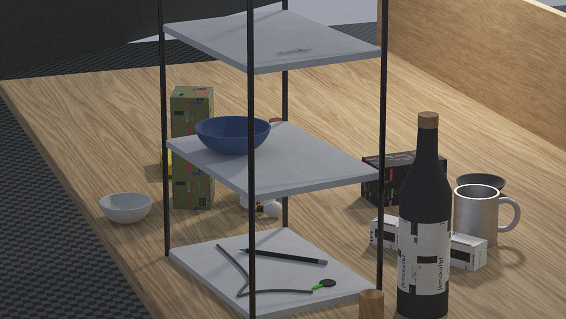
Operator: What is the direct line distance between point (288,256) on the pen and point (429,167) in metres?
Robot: 0.35m
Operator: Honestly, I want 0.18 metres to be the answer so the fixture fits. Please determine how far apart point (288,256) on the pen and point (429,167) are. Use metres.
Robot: 0.35m
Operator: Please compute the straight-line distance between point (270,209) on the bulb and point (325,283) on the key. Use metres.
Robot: 0.32m
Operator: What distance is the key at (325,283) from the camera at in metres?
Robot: 2.27m
